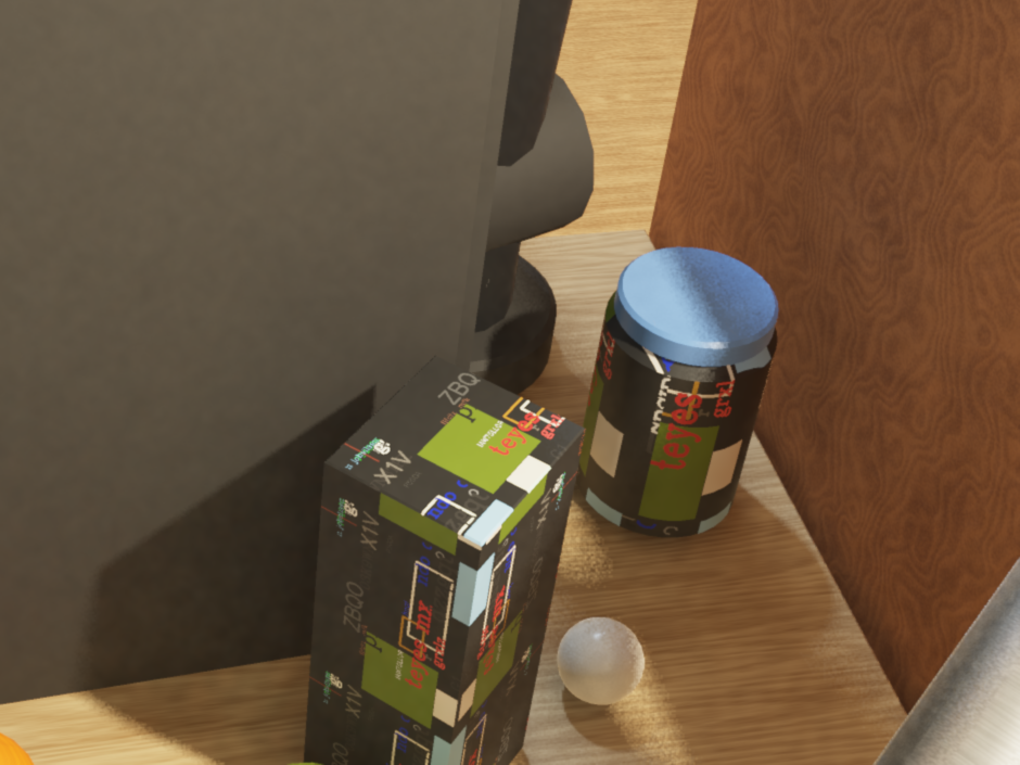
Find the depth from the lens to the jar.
Approximately 83.1 centimeters.
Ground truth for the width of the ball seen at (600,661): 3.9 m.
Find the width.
Roughly 3.9 centimeters. The 3.9 m figure must have the wrong number or unit.
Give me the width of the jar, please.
Approximately 8.1 centimeters.
